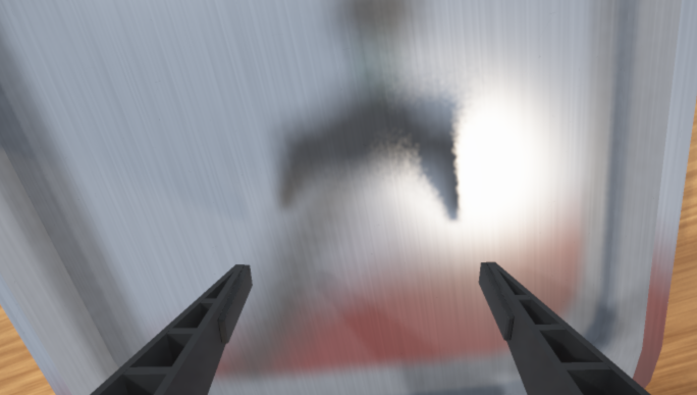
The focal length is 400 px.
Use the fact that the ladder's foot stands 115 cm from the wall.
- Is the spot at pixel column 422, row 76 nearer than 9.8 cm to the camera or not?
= no
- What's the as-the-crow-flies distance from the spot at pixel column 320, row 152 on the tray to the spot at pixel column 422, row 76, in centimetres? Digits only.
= 4.8
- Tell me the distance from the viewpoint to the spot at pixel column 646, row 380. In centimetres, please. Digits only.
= 16.1
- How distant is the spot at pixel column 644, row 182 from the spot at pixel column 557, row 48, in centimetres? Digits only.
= 5.5
